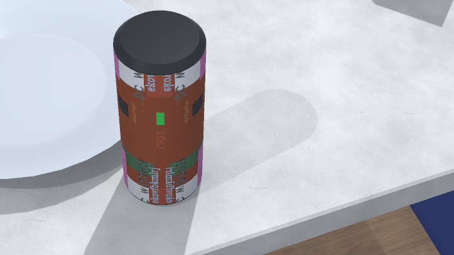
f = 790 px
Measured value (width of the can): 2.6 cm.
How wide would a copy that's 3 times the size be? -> 7.8 cm
